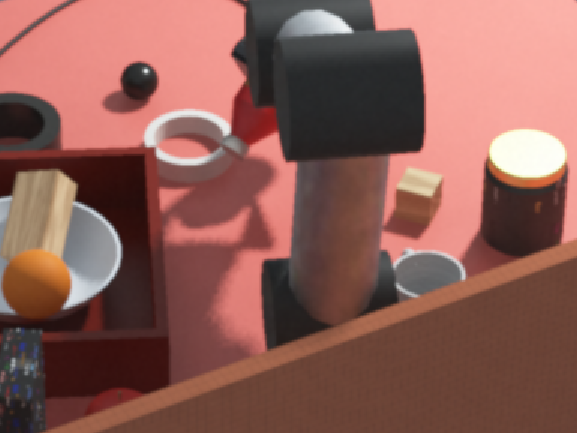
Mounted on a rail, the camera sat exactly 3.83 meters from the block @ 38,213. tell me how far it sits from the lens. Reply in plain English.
The stated value is 3.83 meters.
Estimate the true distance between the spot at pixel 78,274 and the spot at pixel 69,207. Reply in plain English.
I get 0.08 meters.
